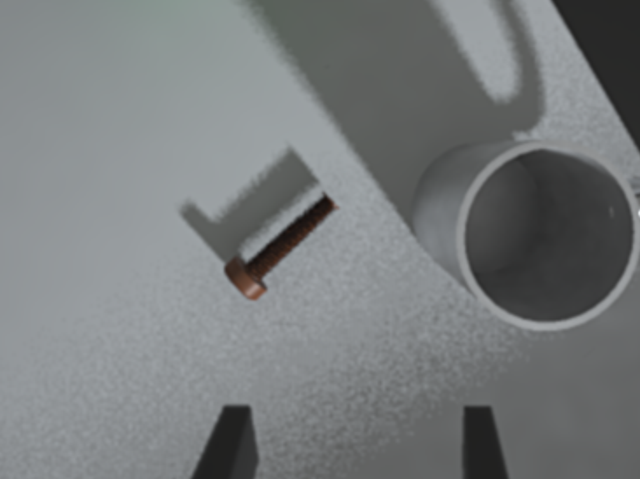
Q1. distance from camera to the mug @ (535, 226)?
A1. 369 millimetres.

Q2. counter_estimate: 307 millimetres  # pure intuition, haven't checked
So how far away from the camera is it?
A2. Roughly 369 millimetres from the viewpoint.

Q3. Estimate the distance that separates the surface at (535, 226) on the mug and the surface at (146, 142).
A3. It's about 198 millimetres.

